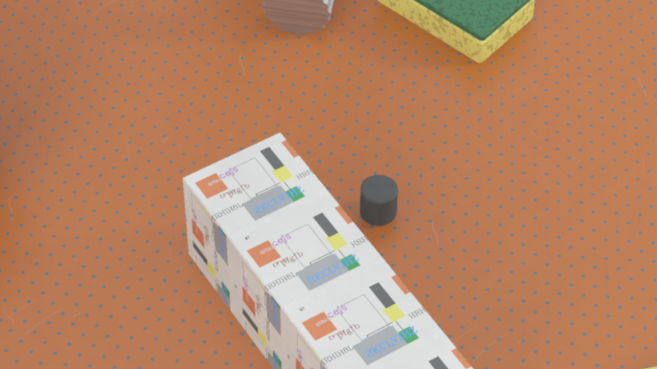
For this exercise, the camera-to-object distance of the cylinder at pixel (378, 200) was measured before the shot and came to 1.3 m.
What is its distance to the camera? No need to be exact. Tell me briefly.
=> 1.3 m, going by the figure you gave.
